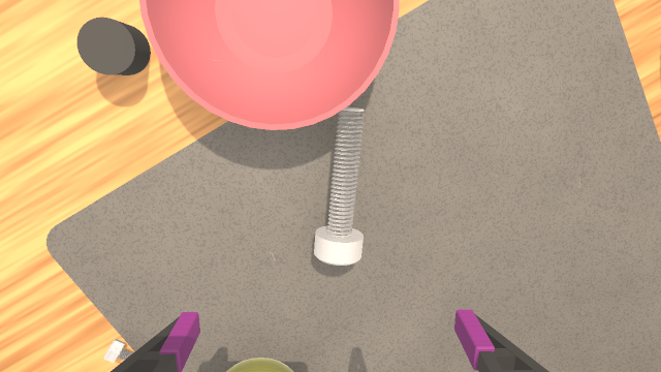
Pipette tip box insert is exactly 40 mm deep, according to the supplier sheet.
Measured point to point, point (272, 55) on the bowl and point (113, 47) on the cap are 83 mm apart.
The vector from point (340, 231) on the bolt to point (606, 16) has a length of 217 mm.
